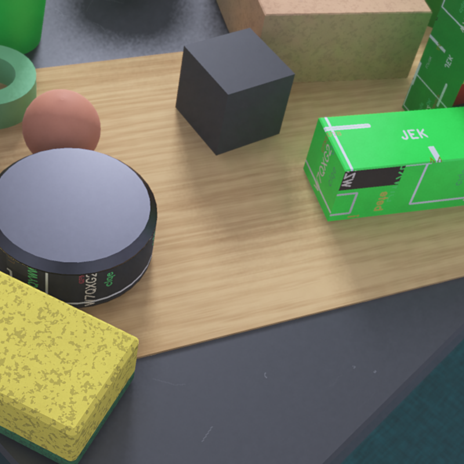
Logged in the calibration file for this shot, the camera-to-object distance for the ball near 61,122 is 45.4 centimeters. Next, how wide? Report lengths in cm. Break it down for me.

Depth = 45.4 cm (as stated)
Opposite edges: (22, 123), (98, 118)
Apparent size = √((98 − 22)² + (123 − 118)²) = 76 px
Focal length ≈ 880 px
Physical size = depth × apparent size ÷ focal length = 45.4 × 76 ÷ 880 = 3.9 cm
